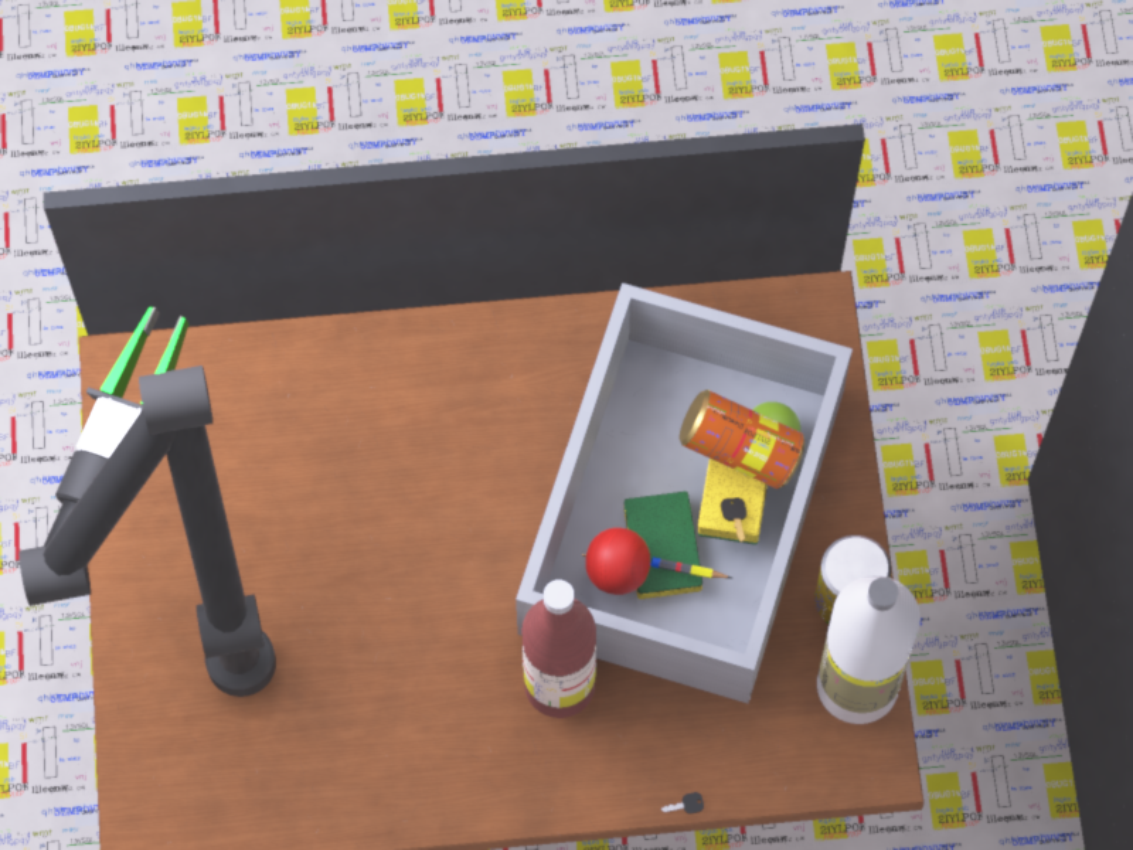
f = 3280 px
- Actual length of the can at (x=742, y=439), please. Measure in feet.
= 0.4
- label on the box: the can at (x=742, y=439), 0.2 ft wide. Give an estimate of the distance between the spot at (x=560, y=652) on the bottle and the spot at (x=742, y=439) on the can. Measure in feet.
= 1
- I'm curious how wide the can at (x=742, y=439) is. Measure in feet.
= 0.2
